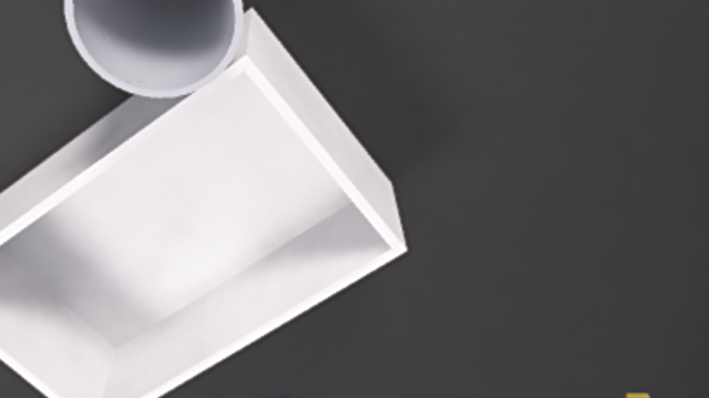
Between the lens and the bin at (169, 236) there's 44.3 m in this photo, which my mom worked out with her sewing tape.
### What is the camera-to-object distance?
44.3 m can't be right. It looks like about 44.3 cm.

